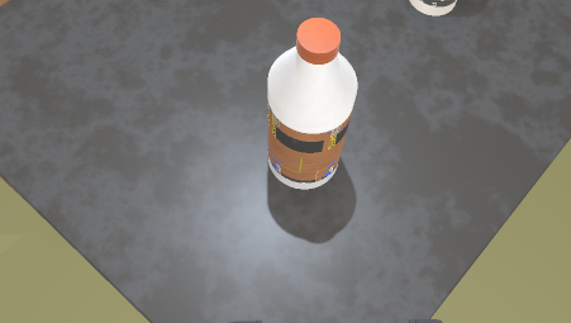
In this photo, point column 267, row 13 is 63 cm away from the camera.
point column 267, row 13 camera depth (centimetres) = 63
